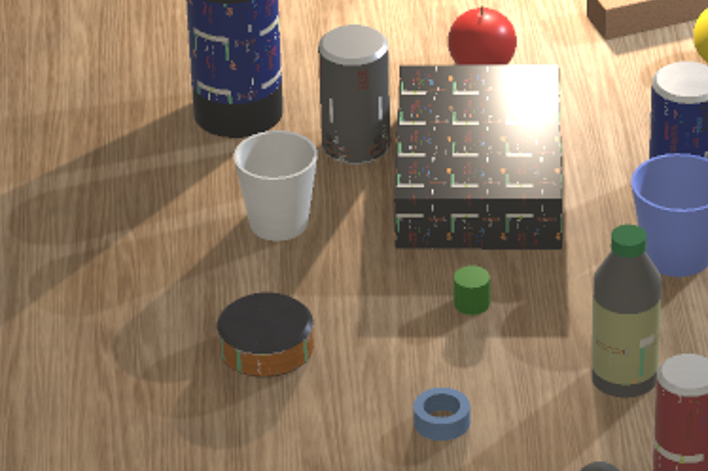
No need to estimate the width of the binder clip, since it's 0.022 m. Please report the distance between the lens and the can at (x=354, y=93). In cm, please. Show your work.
Physical span ≈ 6.4 cm
Edges: (320, 95), (388, 93)
Span in pixels = sqrt((388 - 320)^2 + (95 - 93)^2) = 68 px
Focal length ≈ 3270 px
Depth = focal length * physical span / span in pixels = 3270 * 6.4 / 68 = 307.8 cm
